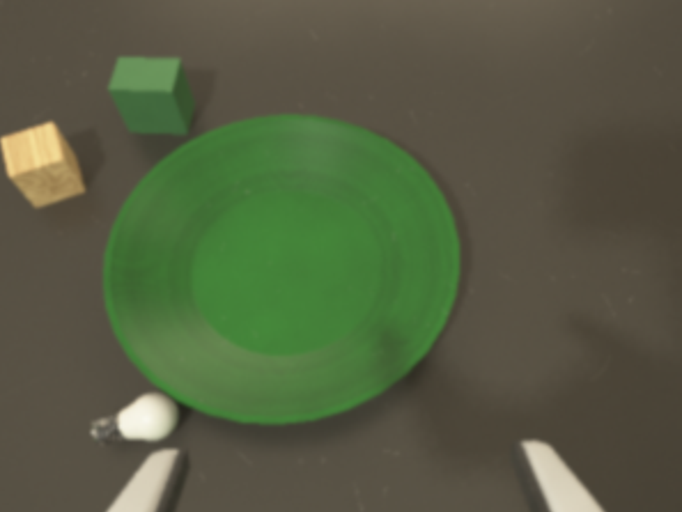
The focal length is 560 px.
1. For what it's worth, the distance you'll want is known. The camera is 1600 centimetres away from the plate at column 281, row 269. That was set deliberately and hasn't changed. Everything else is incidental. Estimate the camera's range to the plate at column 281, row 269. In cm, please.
About 29 centimetres, going by the photo. Is 1600 centimetres a typo?
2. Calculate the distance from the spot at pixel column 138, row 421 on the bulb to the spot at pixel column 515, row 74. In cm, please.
Roughly 30 centimetres.
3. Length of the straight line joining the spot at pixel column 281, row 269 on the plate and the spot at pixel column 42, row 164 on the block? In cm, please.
Roughly 14 centimetres.
